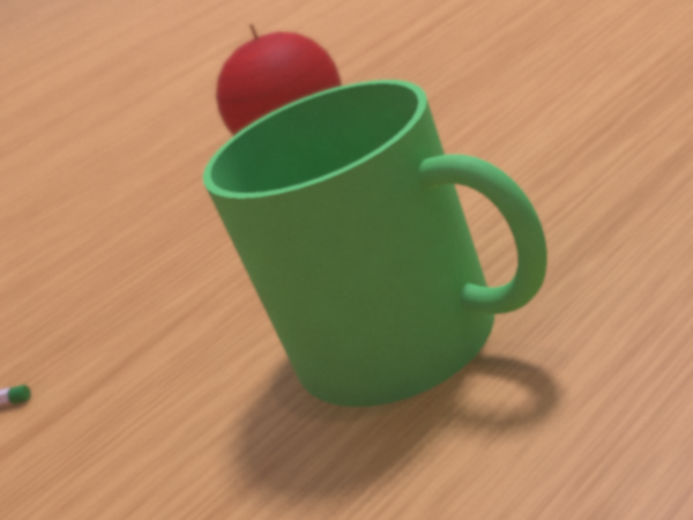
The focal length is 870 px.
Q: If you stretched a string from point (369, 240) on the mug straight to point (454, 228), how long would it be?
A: Estimated: 1.5 inches.
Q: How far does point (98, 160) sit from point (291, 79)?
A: That's roughly 9.8 inches.
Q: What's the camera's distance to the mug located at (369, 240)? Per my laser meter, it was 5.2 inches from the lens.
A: It's 5.2 inches, as stated.
